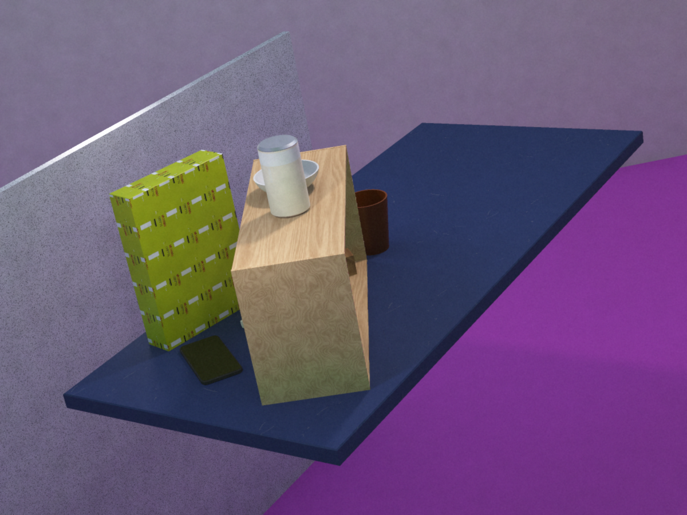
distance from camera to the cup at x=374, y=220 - 2.41 meters
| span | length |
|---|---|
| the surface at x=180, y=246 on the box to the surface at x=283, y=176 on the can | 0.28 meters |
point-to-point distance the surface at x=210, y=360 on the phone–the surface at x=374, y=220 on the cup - 0.45 meters
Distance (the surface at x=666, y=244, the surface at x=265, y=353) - 2.61 meters
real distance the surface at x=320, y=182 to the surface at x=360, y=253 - 0.27 meters
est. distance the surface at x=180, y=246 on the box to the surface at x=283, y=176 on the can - 0.28 meters
